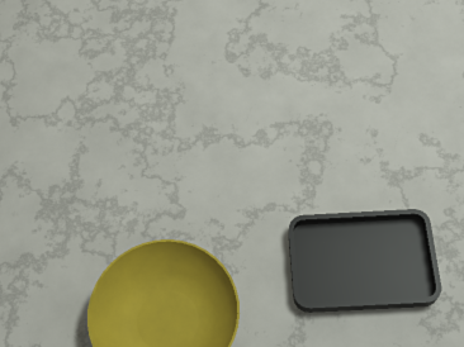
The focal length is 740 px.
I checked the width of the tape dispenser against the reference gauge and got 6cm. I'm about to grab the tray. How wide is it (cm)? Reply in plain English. The tray has a width of 12.8 cm.
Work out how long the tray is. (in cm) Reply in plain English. The true length of the tray, not its pixel size, is 18.2 cm.
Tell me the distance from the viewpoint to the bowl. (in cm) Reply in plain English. The depth at the bowl is 93.2 cm.
